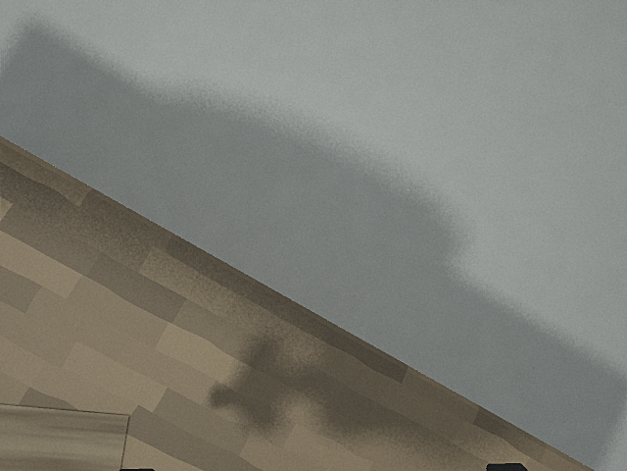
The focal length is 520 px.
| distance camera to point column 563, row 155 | 1075 mm. |
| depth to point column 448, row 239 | 1021 mm. |
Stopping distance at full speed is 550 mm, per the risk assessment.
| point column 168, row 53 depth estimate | 939 mm. |
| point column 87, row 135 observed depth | 908 mm. |
